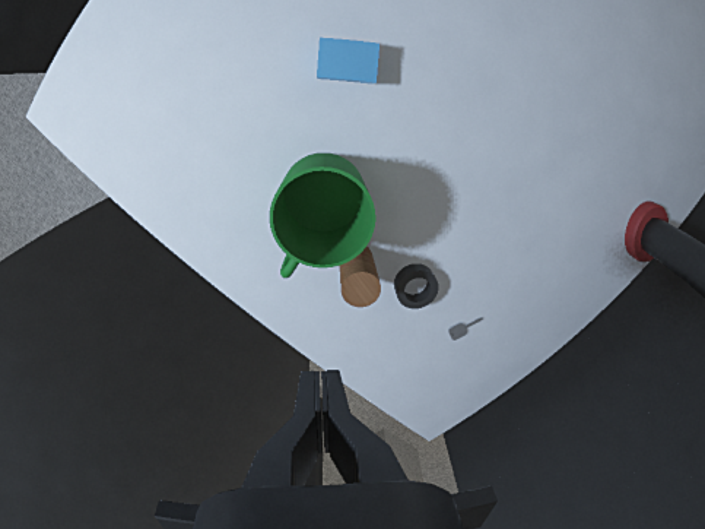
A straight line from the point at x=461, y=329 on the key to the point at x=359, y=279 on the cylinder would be 7.8 inches long.
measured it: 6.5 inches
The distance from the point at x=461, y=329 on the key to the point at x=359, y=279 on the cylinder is 6.5 inches.
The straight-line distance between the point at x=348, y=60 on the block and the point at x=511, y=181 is 7.4 inches.
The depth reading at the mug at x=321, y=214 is 12.5 inches.
